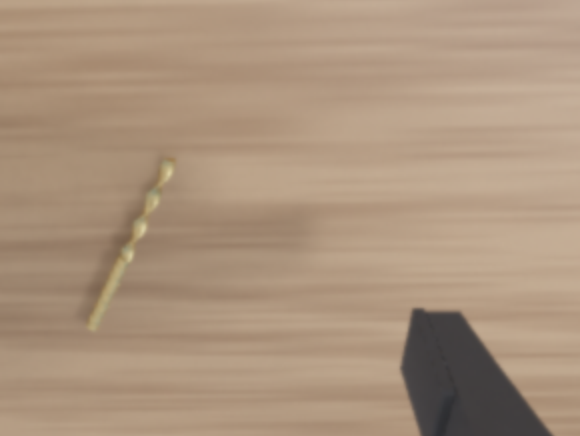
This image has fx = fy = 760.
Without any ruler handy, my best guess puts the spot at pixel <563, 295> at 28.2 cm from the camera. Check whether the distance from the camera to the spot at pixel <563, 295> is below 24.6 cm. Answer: Yes
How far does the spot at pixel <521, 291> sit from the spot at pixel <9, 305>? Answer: 13.3 cm
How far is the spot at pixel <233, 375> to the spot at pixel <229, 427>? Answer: 2.1 cm
